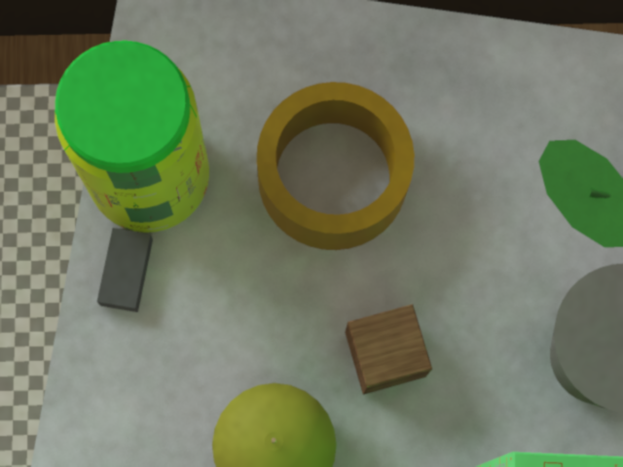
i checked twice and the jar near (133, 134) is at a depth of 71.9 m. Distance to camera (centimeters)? 71.9 m can't be right. It looks like about 71.9 cm.
